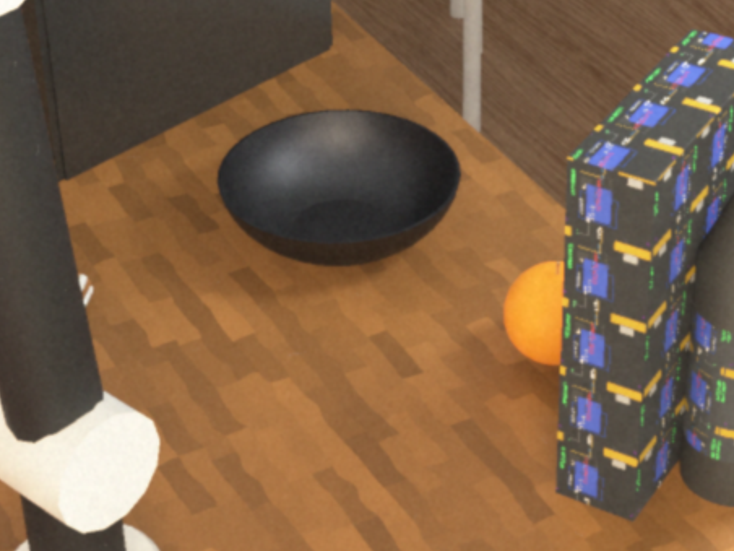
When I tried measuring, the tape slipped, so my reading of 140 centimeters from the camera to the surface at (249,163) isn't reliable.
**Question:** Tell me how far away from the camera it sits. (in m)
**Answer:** 1.78 m

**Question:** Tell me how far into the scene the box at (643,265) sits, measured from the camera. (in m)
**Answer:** 1.34 m

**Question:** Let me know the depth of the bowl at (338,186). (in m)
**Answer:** 1.8 m

